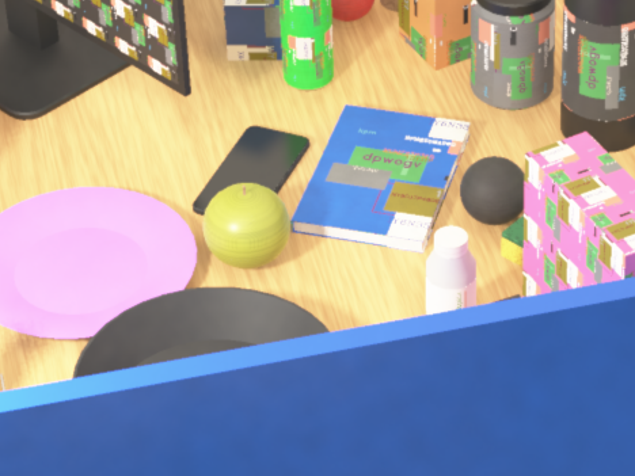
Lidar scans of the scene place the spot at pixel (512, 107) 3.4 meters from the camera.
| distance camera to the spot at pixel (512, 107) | 3.4 meters |
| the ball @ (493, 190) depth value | 3.2 meters |
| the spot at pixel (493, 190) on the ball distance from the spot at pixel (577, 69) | 0.2 meters |
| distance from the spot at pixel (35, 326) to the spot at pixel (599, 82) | 0.8 meters |
